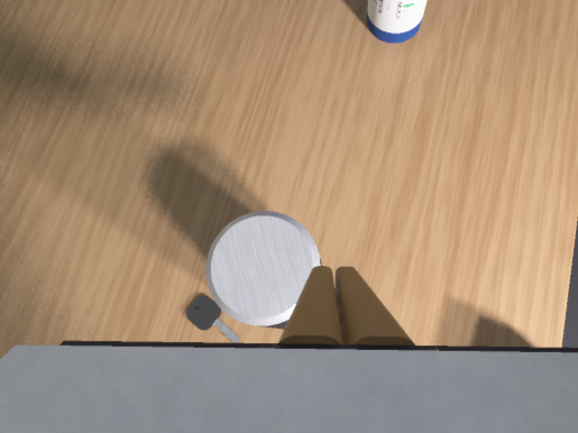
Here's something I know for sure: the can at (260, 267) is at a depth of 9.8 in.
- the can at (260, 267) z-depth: 9.8 in
